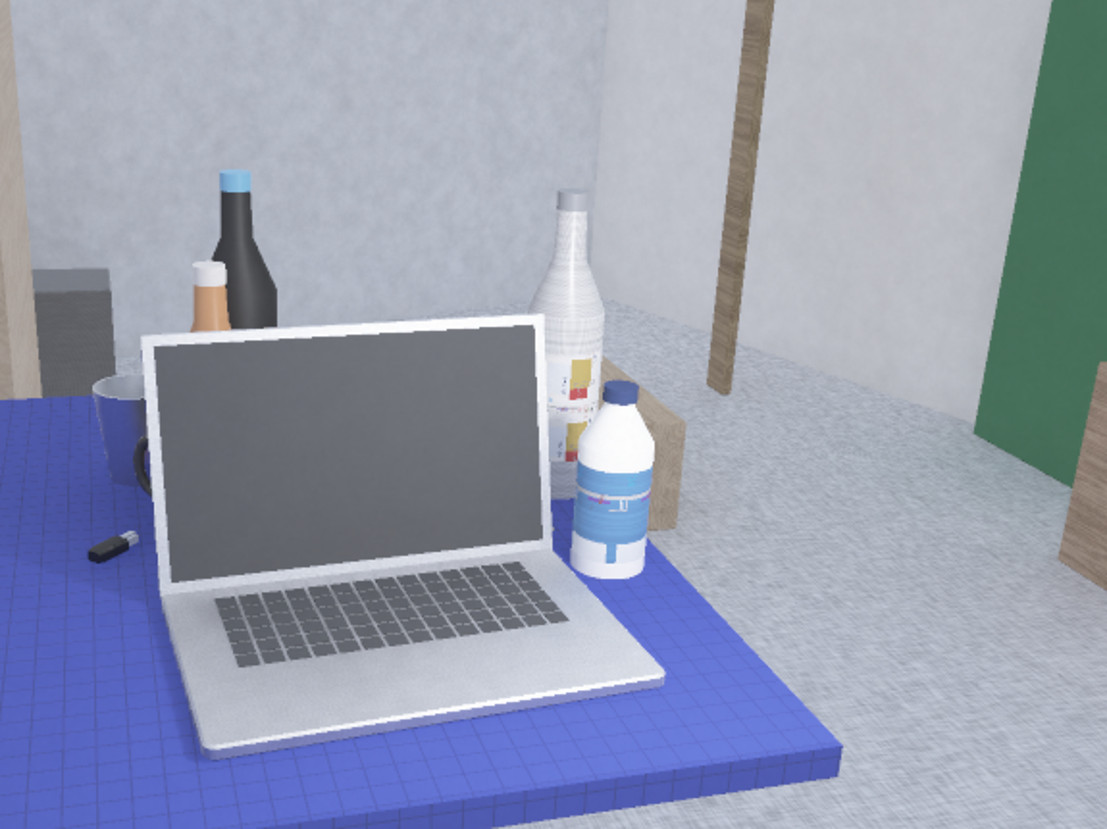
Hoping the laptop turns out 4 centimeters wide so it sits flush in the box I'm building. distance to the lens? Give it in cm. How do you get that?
Physical span ≈ 34.3 cm
Opposite edges: (156, 551), (550, 487)
Apparent span = sqrt((550 - 156)^2 + (551 - 487)^2) = 399 px
Focal length ≈ 1310 px
Depth = focal length * physical span / apparent span = 1310 * 34.3 / 399 = 112.6 cm
